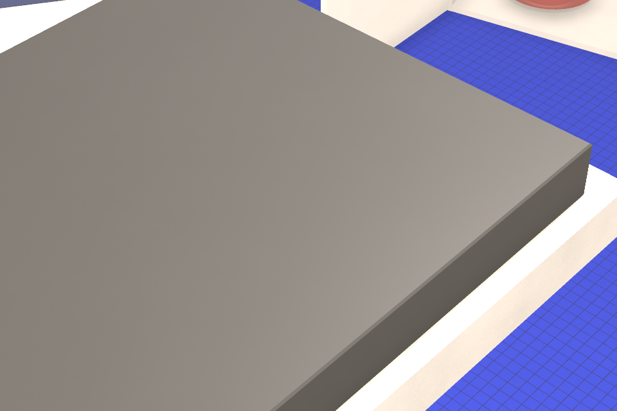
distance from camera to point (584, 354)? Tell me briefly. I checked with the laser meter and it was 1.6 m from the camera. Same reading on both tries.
Using the given value, 1.6 m.
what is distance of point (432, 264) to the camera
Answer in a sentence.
That's 0.407 m.
